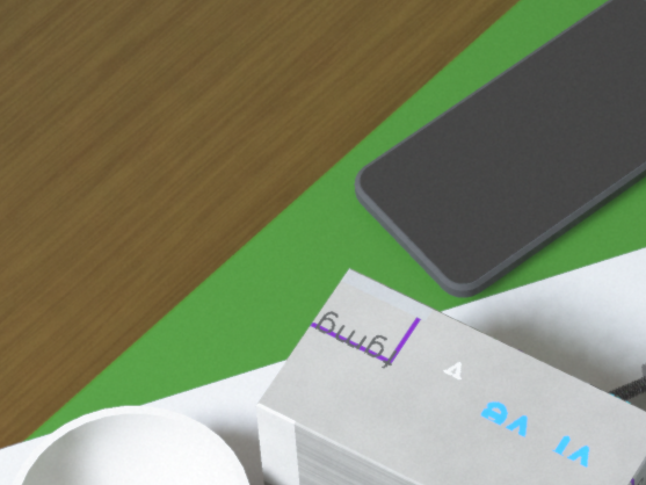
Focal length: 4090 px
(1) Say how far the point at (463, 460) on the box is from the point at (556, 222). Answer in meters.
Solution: ~0.15 meters
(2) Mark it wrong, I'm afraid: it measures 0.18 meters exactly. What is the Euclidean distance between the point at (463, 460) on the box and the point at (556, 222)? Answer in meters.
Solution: 0.18 meters
